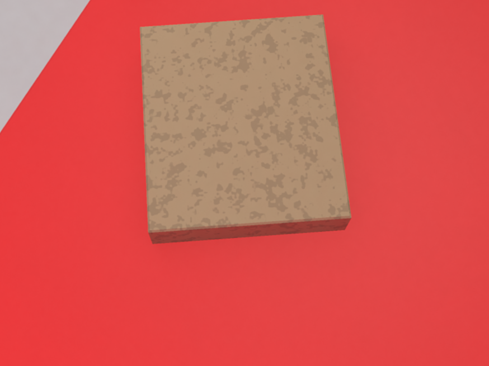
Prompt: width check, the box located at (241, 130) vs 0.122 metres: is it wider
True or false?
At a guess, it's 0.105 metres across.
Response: False.

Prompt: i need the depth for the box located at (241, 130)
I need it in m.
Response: I'd estimate 0.329 metres.

